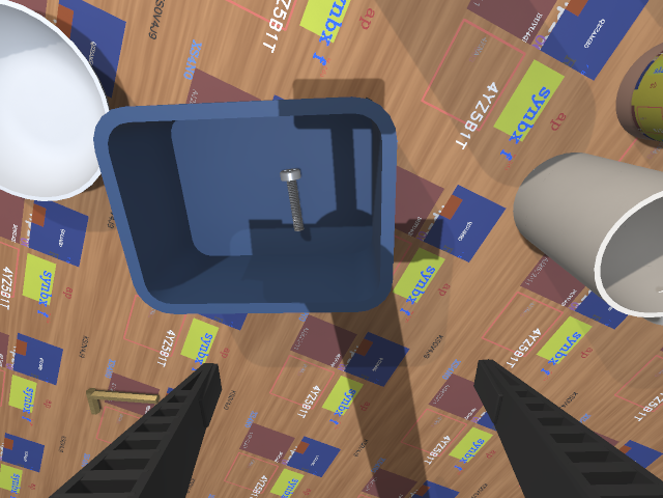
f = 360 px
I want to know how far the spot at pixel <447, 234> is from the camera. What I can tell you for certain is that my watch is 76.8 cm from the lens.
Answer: ~29.4 cm
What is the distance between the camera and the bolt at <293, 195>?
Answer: ~27.2 cm
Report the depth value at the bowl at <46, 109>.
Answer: ~26.4 cm
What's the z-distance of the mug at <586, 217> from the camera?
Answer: ~20 cm
